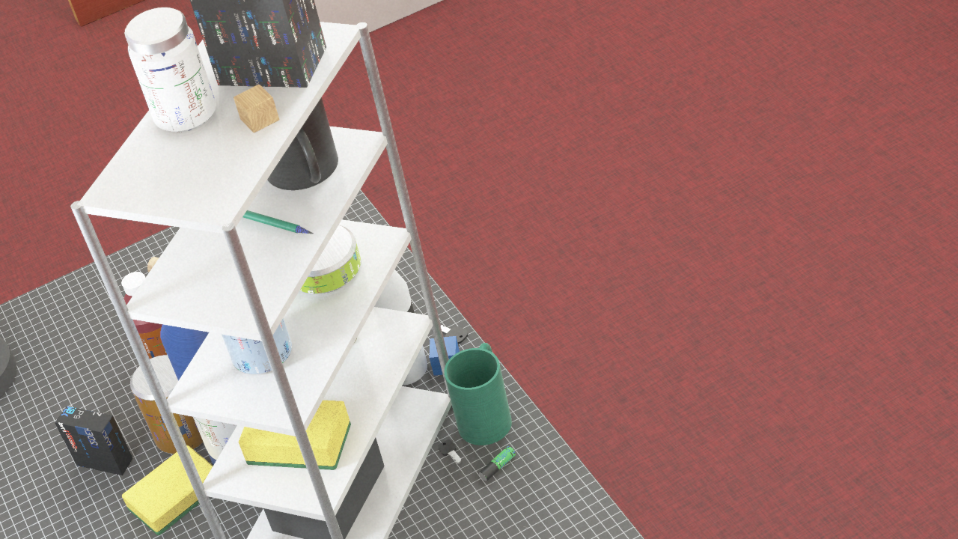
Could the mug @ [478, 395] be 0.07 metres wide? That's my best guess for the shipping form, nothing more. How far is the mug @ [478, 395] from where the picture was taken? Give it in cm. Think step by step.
Actual span ≈ 6.6 cm
Endpoints: (451, 402), (505, 389)
Span in pixels = sqrt((505 - 451)^2 + (402 - 389)^2) = 56 px
Focal length ≈ 1640 px
Distance = focal length * actual span / span in pixels = 1640 * 6.6 / 56 = 193.3 cm
